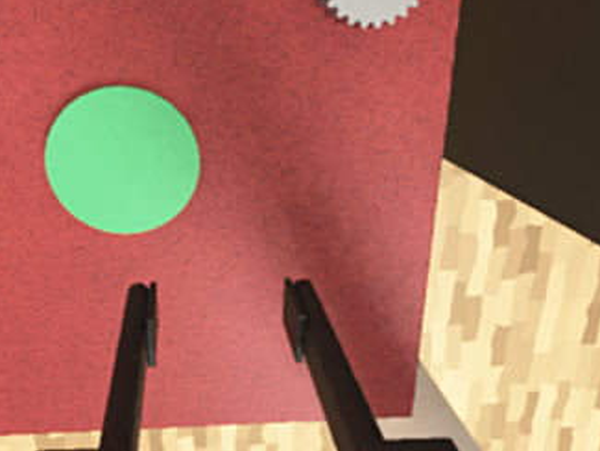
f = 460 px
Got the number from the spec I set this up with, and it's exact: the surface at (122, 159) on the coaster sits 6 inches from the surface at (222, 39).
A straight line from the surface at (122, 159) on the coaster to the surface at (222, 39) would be 6 inches long.
